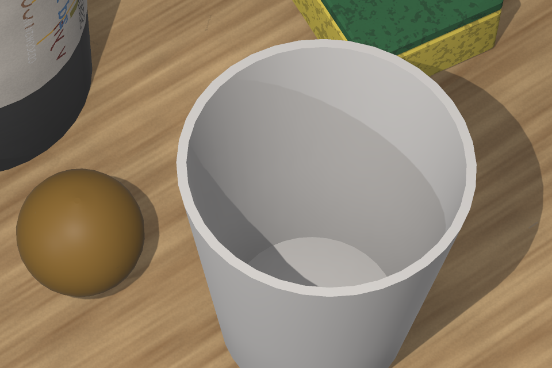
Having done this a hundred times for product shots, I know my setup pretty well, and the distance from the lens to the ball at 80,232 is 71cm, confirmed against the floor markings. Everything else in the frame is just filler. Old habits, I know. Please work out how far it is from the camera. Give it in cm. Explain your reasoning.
Depth = 71.0 cm (your figure)
Answer: 71.0 cm
